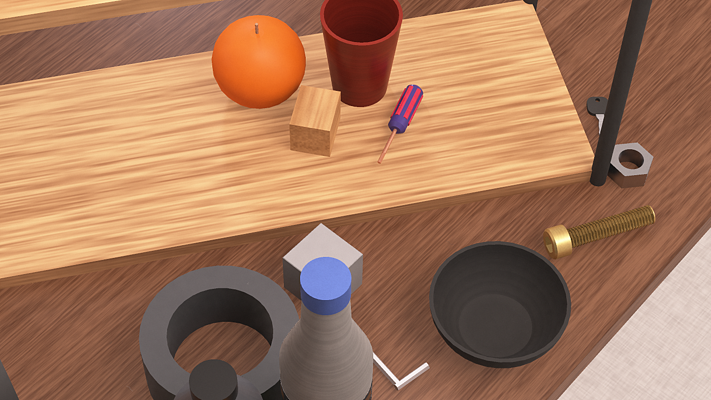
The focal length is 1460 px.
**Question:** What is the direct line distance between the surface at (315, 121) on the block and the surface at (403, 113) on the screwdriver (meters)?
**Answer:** about 0.077 metres

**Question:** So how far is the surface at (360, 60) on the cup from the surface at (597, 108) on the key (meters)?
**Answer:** about 0.215 metres

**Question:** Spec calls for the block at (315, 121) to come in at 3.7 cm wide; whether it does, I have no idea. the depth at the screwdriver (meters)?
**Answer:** about 1.183 metres

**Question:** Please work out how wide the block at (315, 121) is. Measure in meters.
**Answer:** about 0.038 metres

